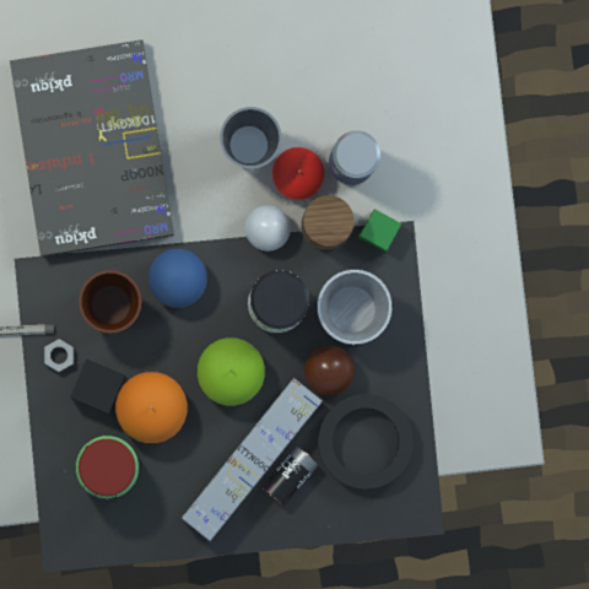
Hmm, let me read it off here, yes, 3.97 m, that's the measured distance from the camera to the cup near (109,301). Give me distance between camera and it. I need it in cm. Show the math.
Depth = 397.0 cm (your figure)
Answer: 397.0 cm
